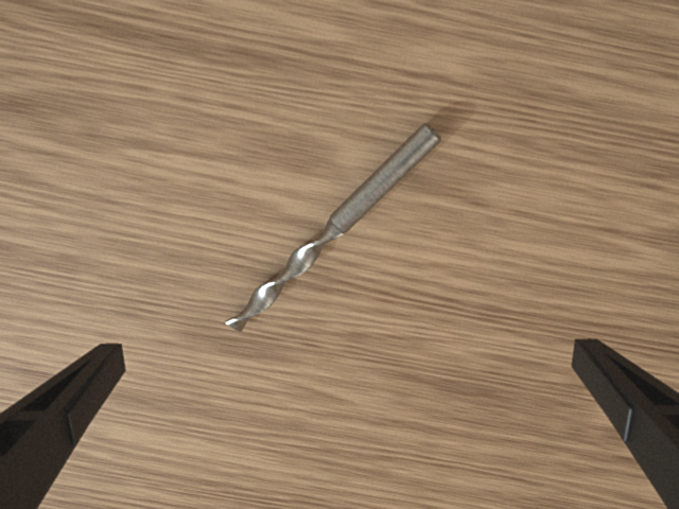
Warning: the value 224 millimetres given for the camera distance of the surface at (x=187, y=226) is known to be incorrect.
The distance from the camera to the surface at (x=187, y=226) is 195 millimetres.
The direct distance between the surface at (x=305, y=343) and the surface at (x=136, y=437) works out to 81 millimetres.
